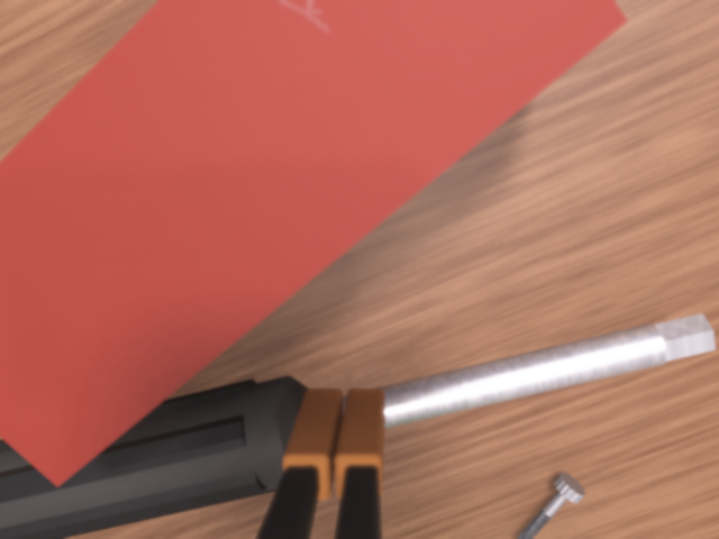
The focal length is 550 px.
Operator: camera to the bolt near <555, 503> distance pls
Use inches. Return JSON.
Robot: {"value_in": 5.1}
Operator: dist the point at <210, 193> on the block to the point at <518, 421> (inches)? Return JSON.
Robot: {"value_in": 3.6}
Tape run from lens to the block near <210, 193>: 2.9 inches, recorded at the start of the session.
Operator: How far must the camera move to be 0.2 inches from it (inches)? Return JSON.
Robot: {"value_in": 2.7}
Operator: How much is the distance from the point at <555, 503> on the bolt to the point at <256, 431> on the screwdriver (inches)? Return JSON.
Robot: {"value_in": 2.9}
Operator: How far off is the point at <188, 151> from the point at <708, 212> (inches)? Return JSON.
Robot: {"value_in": 4}
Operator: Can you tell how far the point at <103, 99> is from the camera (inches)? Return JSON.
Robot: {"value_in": 2.8}
